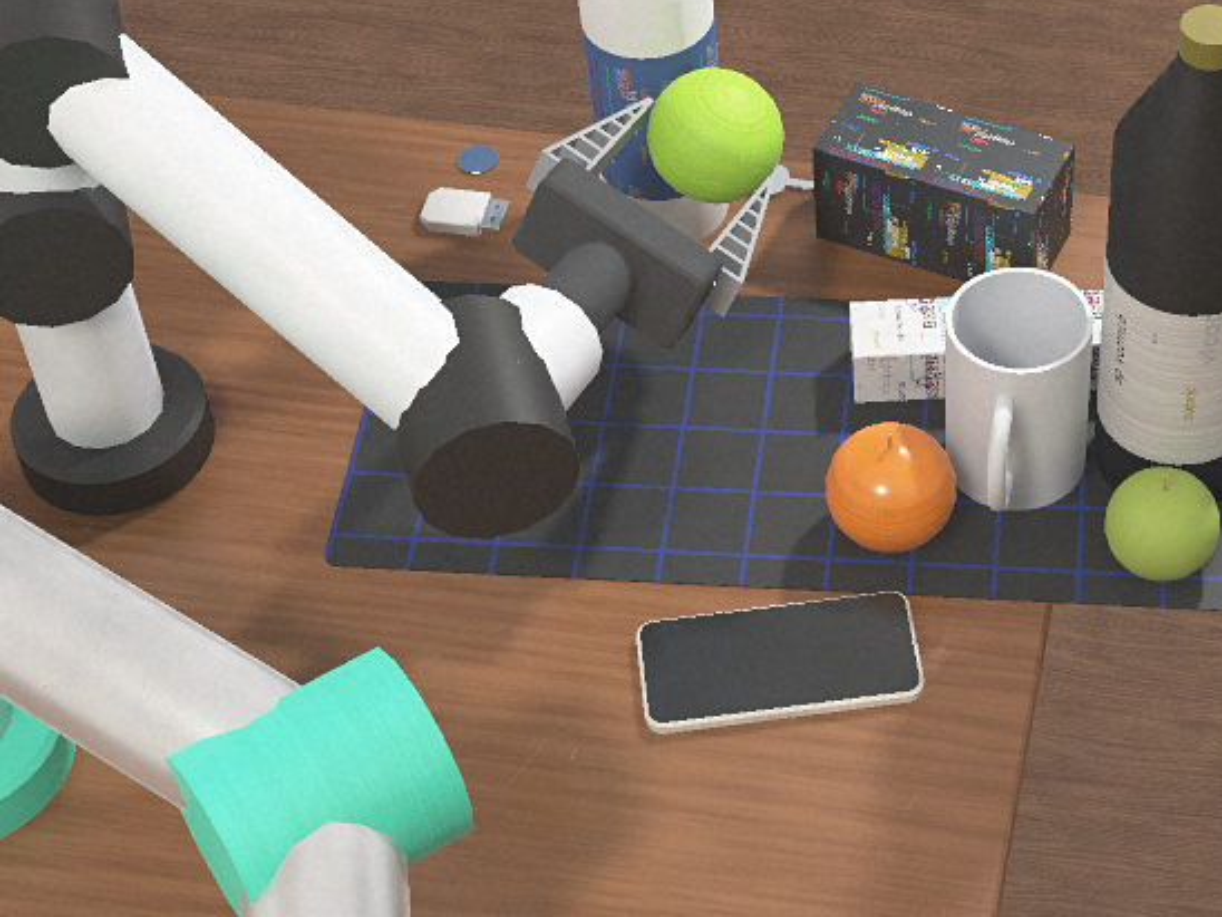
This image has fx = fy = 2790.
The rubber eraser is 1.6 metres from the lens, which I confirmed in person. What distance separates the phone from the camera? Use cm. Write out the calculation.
Physical span: about 14.5 cm
Edge pixels: (640, 679), (914, 645)
Apparent span = sqrt((914 - 640)^2 + (679 - 645)^2) = 276 px
Depth = focal length * physical span / apparent span = 2790 * 14.5 / 276 = 146.6 cm
